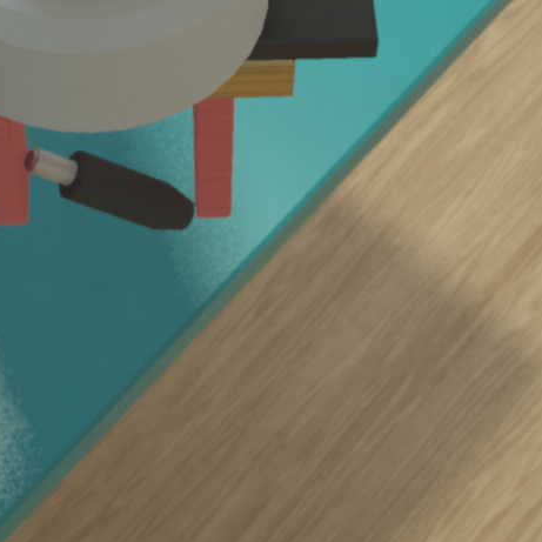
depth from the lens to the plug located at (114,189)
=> 327 mm.
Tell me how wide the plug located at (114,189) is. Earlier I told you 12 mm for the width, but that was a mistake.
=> 11 mm.
